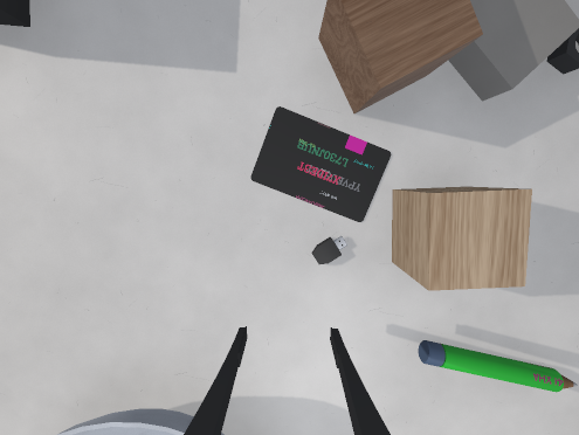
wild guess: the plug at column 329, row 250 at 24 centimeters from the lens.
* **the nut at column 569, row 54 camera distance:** 17.4 centimeters
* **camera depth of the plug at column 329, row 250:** 19.6 centimeters
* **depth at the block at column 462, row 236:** 14.8 centimeters
